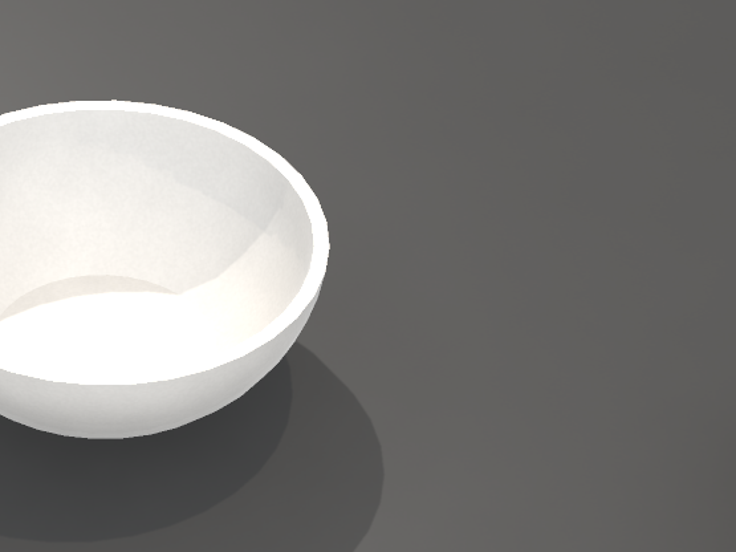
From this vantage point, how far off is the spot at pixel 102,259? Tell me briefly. Around 87 centimeters.
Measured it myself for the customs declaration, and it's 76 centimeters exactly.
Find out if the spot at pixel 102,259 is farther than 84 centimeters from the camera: no
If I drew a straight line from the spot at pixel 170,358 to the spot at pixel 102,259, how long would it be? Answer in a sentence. I get 3 centimeters.
